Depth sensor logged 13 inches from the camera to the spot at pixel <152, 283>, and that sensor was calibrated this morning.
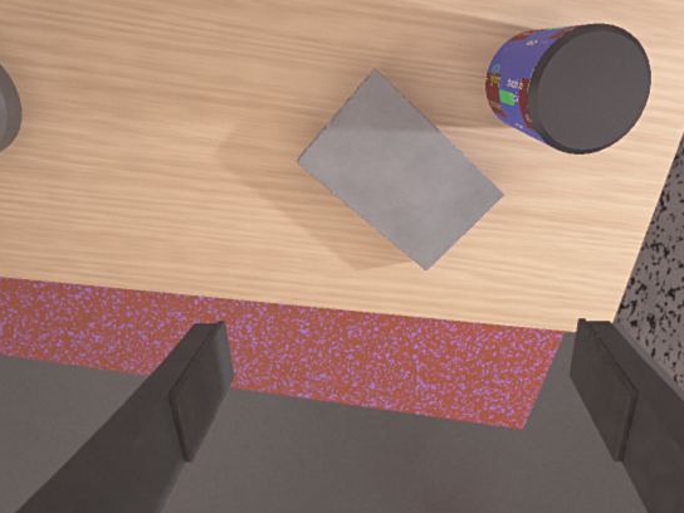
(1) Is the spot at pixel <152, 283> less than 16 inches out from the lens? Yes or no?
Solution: yes
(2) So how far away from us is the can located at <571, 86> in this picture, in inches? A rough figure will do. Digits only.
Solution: 8
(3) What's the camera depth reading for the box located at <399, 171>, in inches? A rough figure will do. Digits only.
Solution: 11
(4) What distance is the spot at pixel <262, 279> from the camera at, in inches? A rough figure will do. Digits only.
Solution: 13
